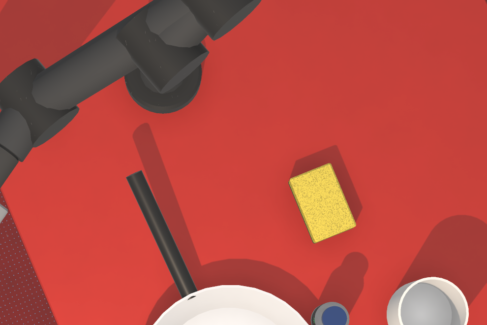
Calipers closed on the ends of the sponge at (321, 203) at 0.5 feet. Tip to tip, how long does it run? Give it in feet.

0.5 feet

